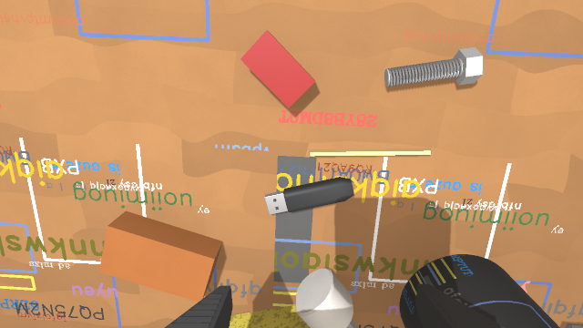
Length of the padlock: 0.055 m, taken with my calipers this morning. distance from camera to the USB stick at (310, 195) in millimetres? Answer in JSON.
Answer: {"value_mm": 192}
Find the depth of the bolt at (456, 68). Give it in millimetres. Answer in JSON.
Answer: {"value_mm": 167}
